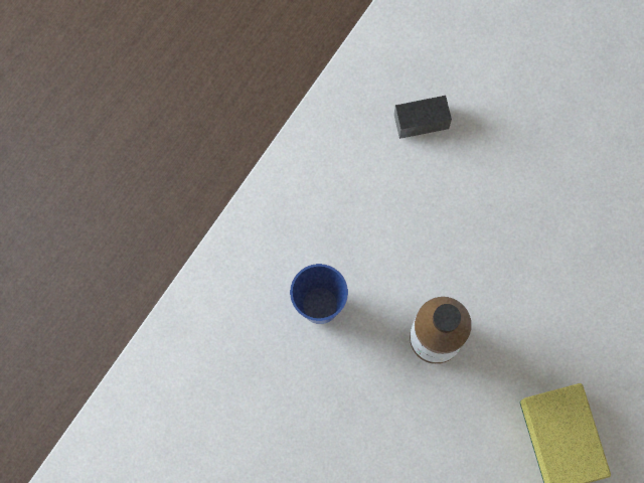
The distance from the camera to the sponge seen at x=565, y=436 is 1.33 m.
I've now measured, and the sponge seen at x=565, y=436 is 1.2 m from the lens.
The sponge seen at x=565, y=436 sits 1.2 m from the camera.
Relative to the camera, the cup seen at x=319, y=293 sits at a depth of 1.26 m.
